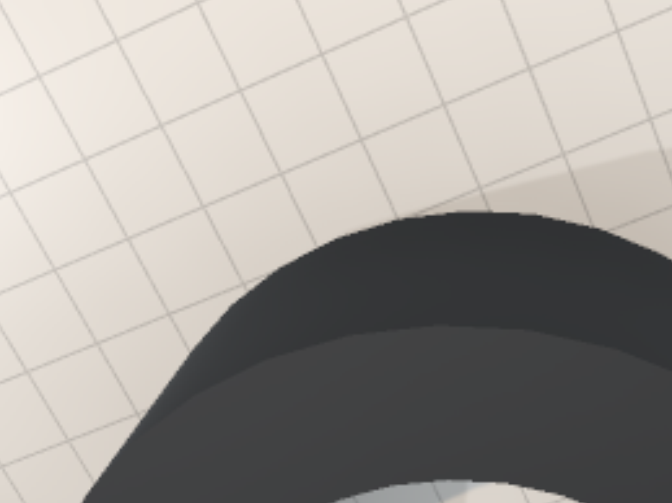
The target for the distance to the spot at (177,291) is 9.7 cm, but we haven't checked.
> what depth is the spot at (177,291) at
19.3 cm
